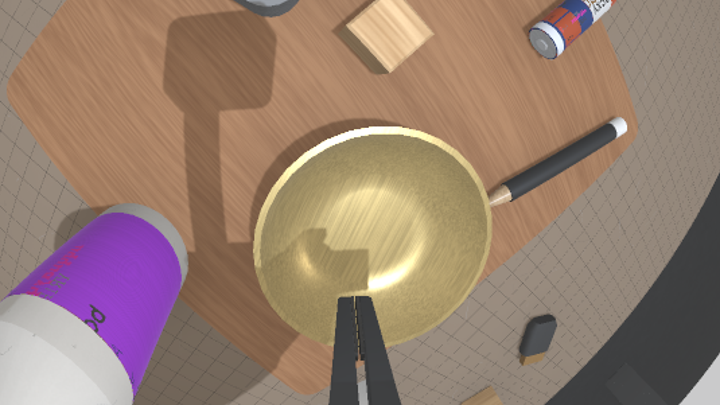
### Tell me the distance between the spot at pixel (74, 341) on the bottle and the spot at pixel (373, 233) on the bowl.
about 14.7 centimetres

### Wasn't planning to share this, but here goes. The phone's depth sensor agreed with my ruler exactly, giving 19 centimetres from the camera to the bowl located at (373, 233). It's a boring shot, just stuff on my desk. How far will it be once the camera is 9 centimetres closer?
10 centimetres

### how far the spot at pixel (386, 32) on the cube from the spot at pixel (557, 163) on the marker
about 12.8 centimetres

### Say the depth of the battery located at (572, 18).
about 15.5 centimetres

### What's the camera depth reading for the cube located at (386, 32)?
about 13.7 centimetres

